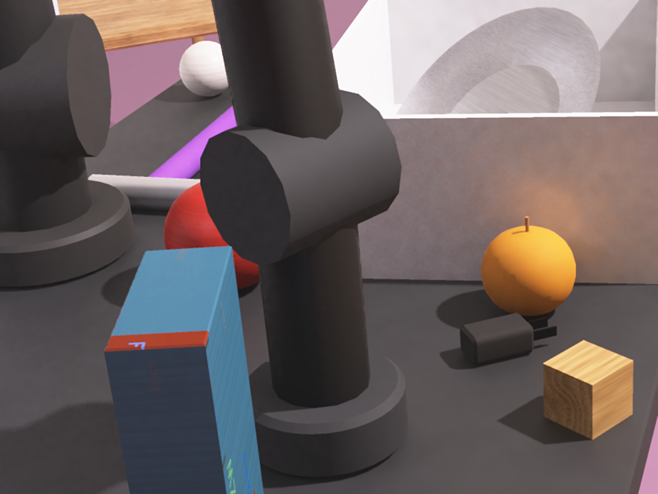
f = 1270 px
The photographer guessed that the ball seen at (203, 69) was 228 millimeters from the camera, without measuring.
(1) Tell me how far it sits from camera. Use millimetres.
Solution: About 1292 millimeters
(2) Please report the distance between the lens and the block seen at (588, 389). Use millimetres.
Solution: About 689 millimeters
